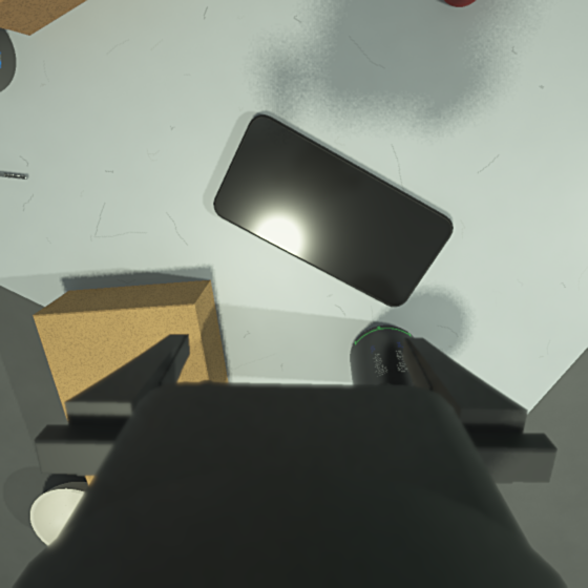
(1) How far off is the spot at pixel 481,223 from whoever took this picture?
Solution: approx. 308 mm
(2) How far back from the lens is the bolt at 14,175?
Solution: approx. 310 mm
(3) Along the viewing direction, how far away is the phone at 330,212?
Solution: approx. 303 mm
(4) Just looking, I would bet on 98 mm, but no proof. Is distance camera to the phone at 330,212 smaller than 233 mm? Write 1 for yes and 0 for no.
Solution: 0
